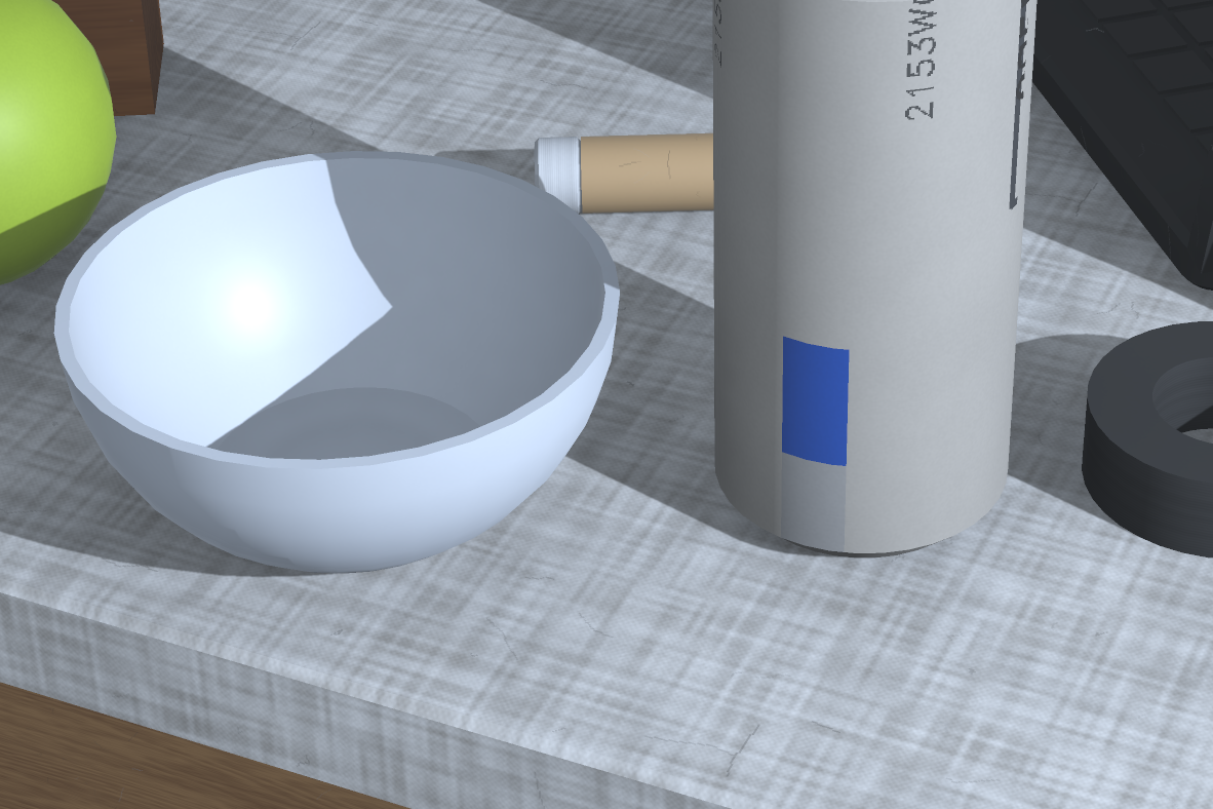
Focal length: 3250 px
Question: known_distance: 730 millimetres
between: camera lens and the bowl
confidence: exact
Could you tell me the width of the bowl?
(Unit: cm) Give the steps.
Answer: Distance from the camera = 73.0 cm (your figure)
Opposite edges: (61, 362), (610, 362)
Apparent size = 610 − 61 = 549 px
Actual size = distance from the camera × apparent size ÷ focal length = 73.0 × 549 ÷ 3250 = 12.3 cm
